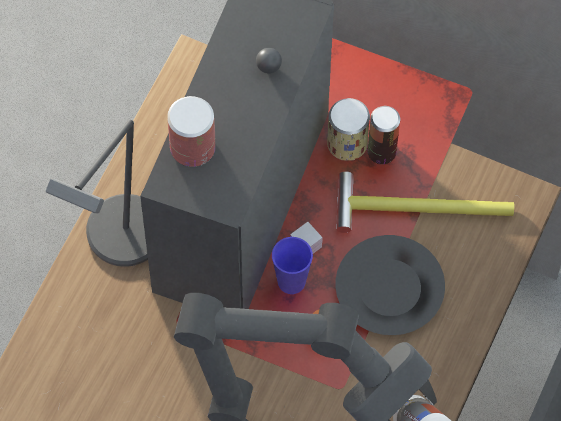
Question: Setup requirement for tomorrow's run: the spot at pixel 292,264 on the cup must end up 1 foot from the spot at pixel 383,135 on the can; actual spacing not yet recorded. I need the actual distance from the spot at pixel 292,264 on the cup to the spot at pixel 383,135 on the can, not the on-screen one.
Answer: The direct distance between the spot at pixel 292,264 on the cup and the spot at pixel 383,135 on the can works out to 0.9 feet.

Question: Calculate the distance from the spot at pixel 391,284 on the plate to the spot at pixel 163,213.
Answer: The straight-line distance between the spot at pixel 391,284 on the plate and the spot at pixel 163,213 is 1.7 feet.

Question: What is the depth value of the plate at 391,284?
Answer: The camera sees the plate at 391,284 at a depth of 12.4 feet.

